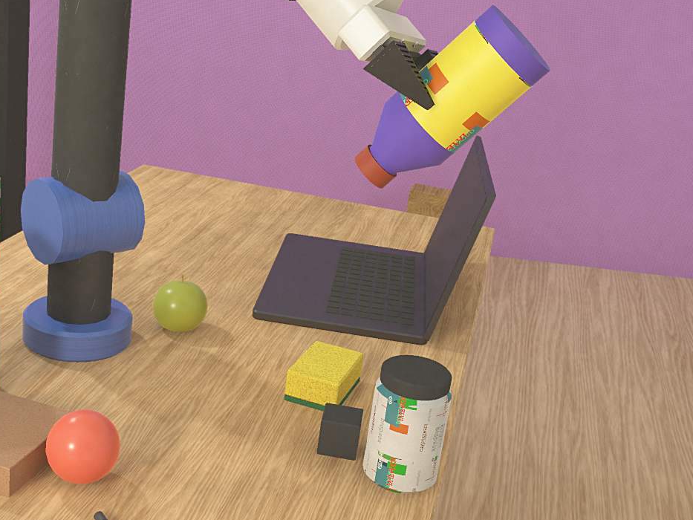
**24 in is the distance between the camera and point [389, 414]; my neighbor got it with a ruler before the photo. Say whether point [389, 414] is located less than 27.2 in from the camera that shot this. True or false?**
True.

